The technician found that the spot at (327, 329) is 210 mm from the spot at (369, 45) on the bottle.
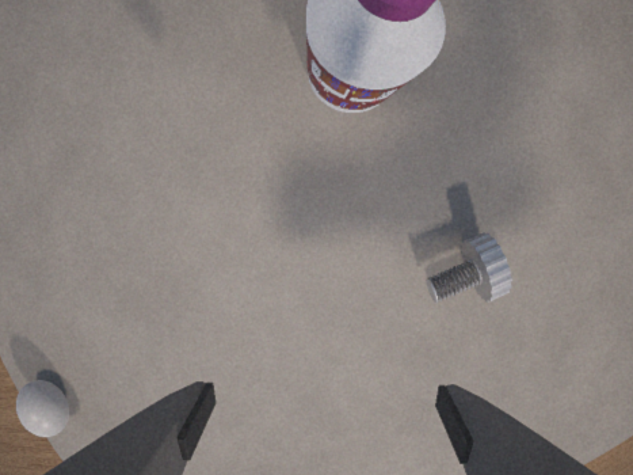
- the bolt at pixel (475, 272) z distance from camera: 239 mm
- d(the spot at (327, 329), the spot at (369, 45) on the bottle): 210 mm
